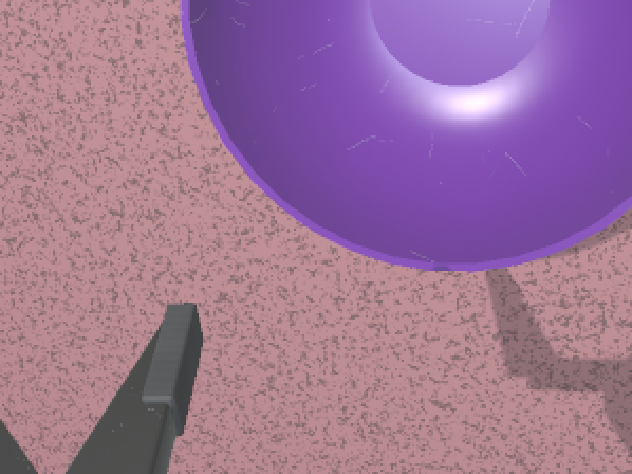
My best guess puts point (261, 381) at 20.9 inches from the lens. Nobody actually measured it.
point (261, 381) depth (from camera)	15 inches
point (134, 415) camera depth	5 inches
